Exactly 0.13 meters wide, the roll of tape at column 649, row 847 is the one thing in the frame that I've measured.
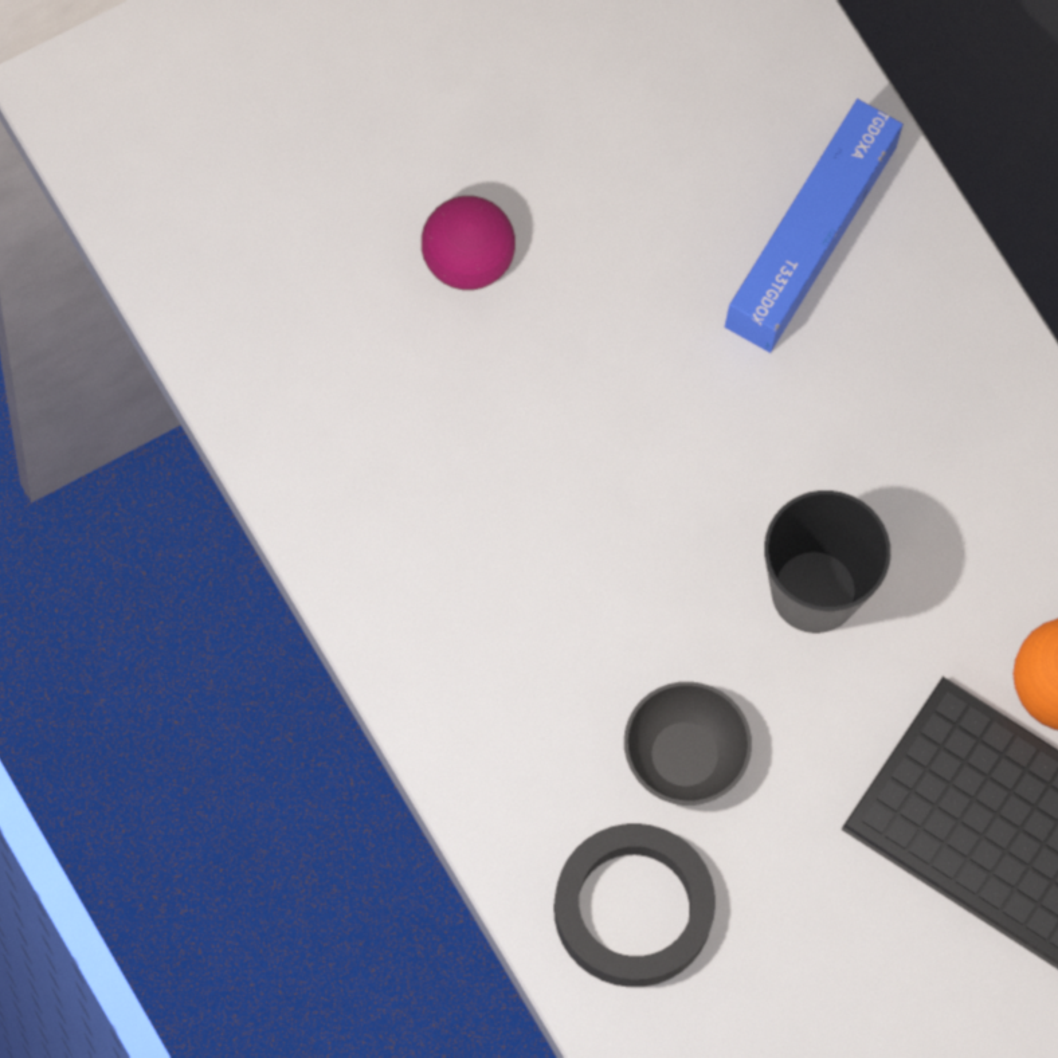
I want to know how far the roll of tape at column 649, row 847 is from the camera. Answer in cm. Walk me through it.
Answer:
Real size = 13.0 cm (given)
Endpoints: (557, 879), (709, 930)
Apparent size = sqrt((709 - 557)^2 + (930 - 879)^2) = 160 px
Focal length: about 5100 px
Distance = focal length * real size / apparent size = 5100 * 13.0 / 160 = 414.4 cm
